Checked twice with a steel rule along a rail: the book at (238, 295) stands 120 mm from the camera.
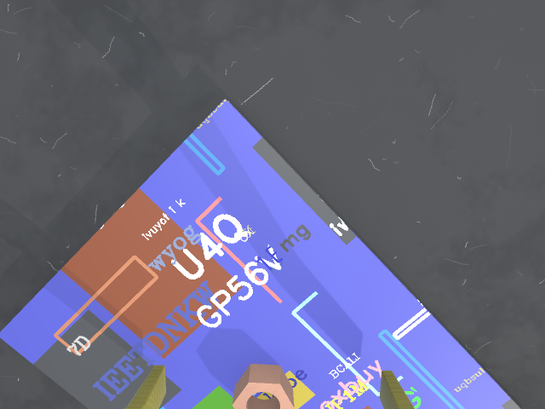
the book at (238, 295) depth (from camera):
120 mm
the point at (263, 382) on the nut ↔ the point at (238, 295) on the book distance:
30 mm
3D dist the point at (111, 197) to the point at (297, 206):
65 mm
